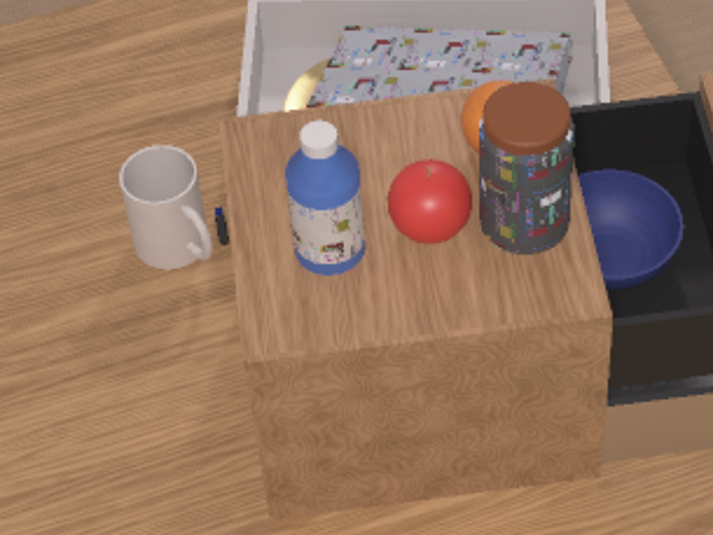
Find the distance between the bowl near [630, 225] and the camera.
188 centimeters.
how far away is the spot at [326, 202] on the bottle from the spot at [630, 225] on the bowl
36 centimeters.
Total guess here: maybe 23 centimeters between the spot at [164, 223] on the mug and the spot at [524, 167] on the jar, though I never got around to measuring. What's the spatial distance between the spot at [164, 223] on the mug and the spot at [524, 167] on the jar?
49 centimeters.
